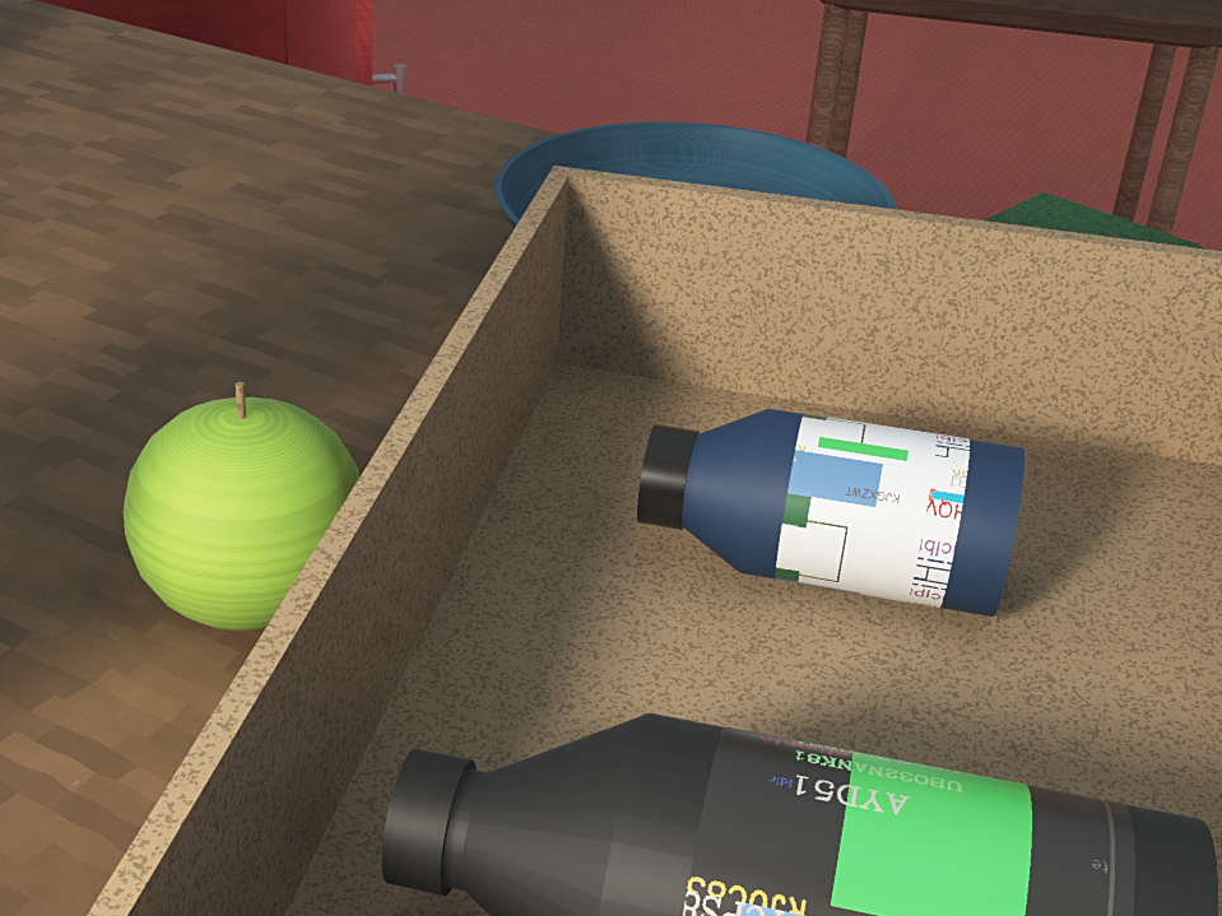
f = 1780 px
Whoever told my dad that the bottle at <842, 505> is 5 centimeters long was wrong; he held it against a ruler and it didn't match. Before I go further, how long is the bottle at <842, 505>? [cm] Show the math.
Distance ≈ 50.1 cm
Endpoints: (643, 471), (1015, 533)
Span in pixels = sqrt((1015 - 643)^2 + (533 - 471)^2) = 377 px
Physical span = distance * span in pixels / focal length = 50.1 * 377 / 1780 = 10.6 cm
